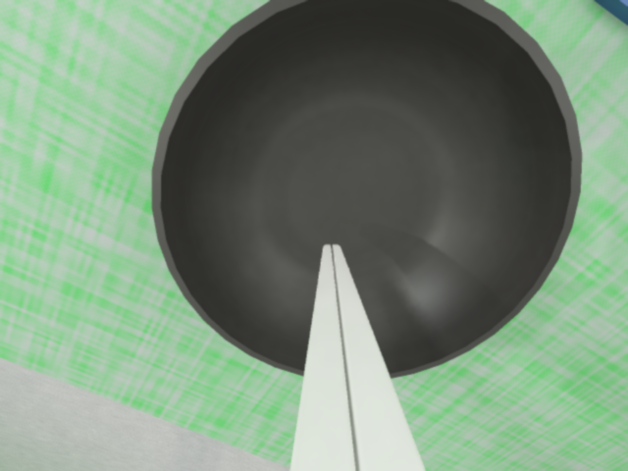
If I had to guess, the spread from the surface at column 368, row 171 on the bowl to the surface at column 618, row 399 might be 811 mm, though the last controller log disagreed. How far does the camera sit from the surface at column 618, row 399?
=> 194 mm
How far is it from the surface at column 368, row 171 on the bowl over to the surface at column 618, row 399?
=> 225 mm
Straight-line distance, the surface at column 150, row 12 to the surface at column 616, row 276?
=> 245 mm
